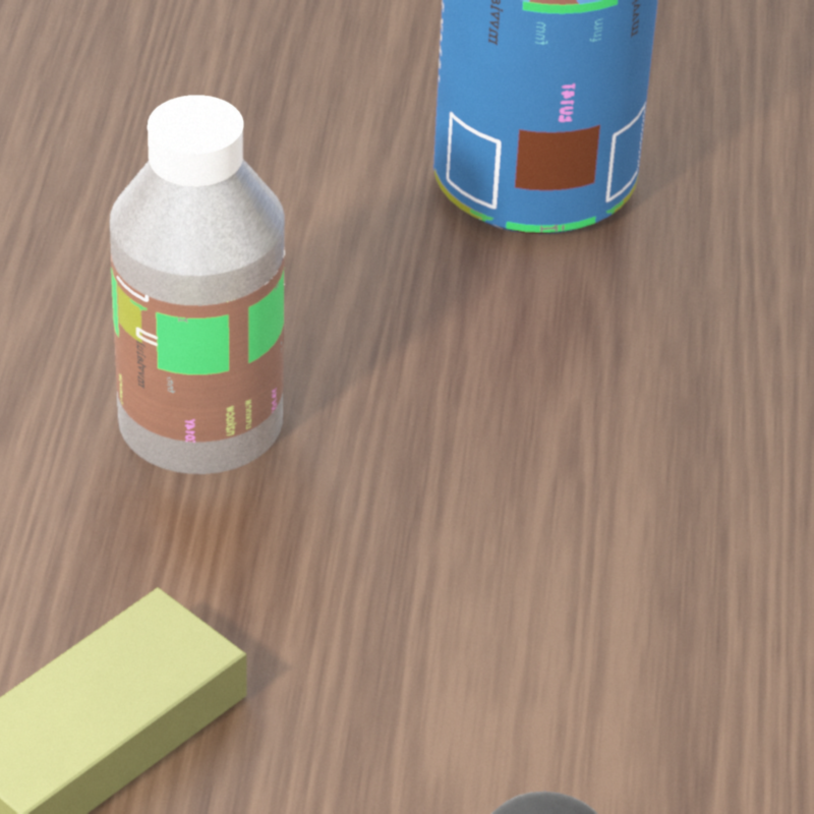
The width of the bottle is 5.6 cm.
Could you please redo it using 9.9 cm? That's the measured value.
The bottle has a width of 9.9 cm.
